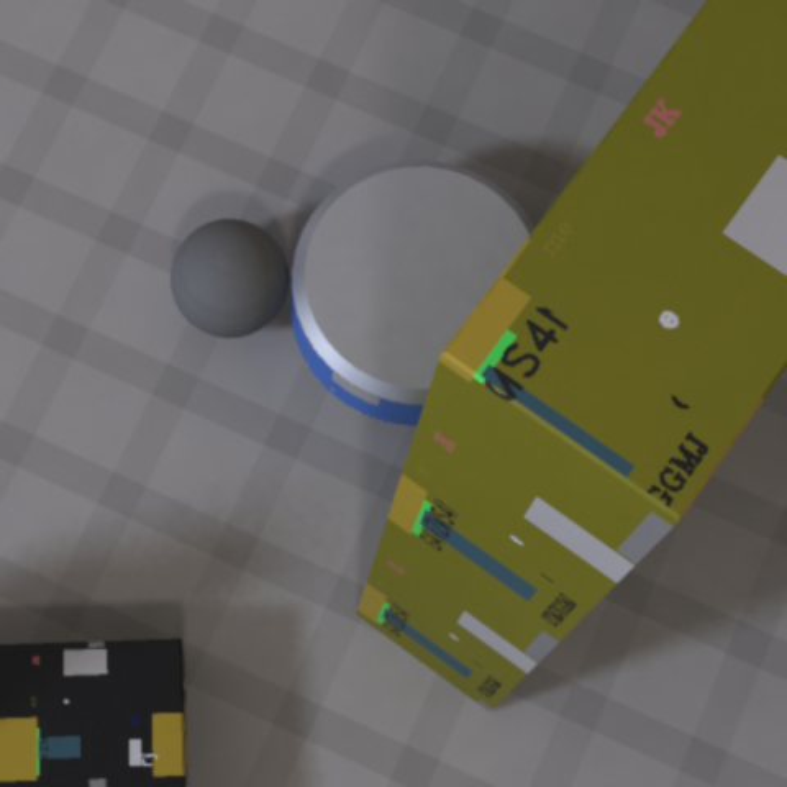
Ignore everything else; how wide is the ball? 3.8 cm.
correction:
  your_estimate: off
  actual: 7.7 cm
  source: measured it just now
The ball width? 7.7 cm.
